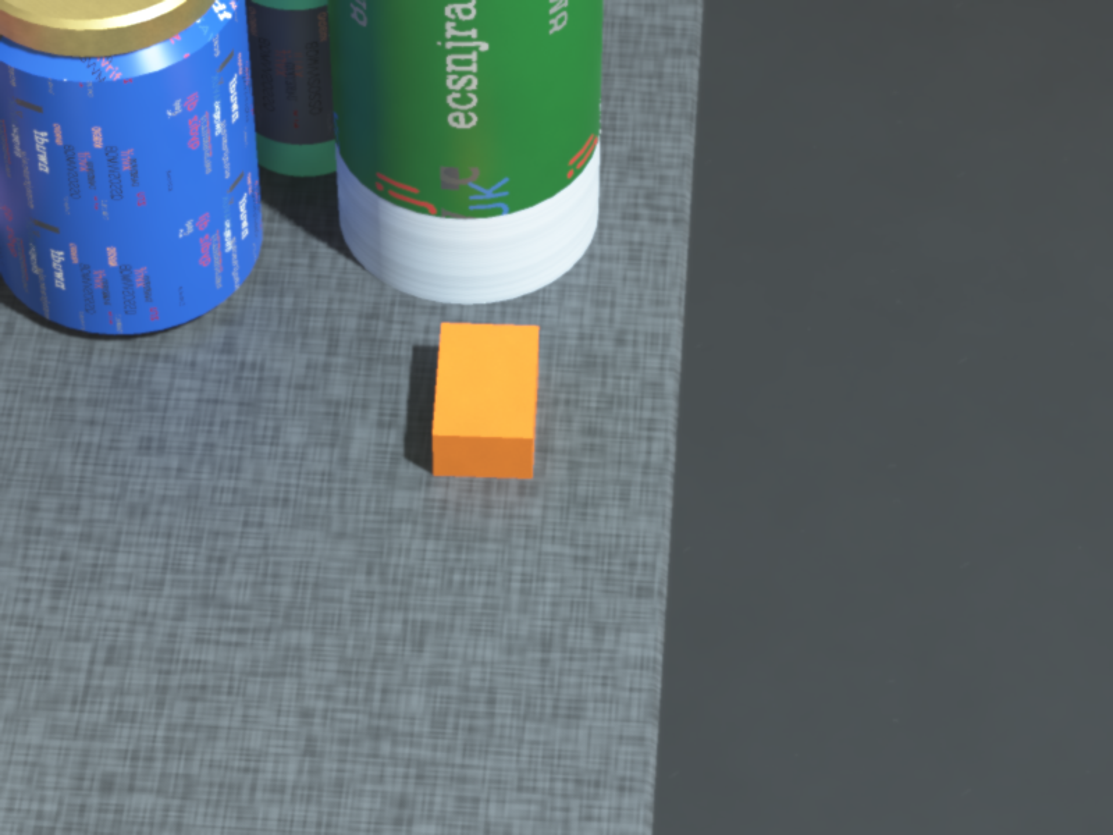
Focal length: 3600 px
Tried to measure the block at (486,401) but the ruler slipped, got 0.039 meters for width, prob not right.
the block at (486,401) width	0.032 meters
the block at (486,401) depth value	1.138 meters
